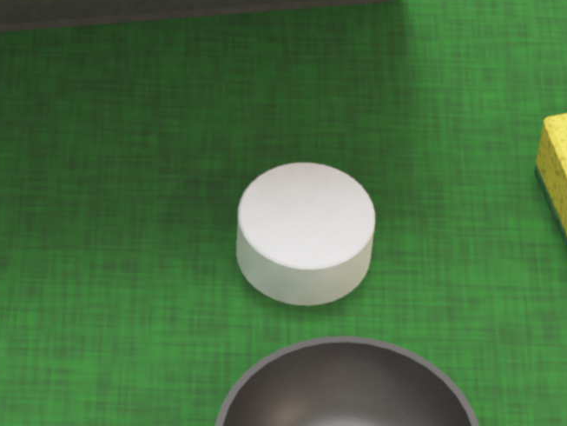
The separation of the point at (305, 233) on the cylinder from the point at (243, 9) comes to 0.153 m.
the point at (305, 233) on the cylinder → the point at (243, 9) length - 0.153 m
